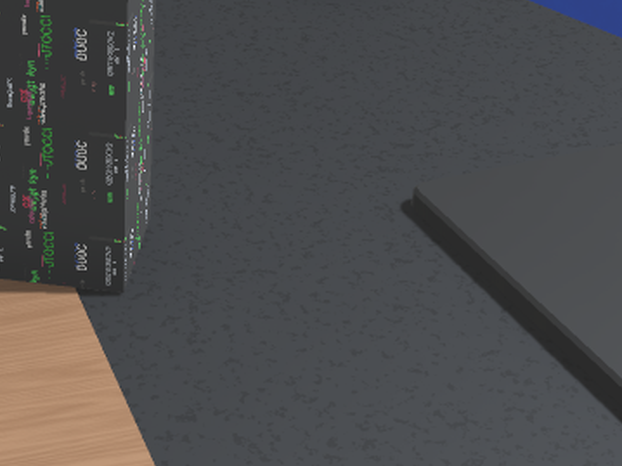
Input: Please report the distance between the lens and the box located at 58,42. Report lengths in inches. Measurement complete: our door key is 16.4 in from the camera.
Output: 24.8 in
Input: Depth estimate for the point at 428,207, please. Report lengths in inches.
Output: 29.9 in
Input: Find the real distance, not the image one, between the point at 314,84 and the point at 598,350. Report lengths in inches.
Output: 11.6 in
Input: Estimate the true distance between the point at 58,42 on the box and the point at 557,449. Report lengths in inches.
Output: 10.3 in
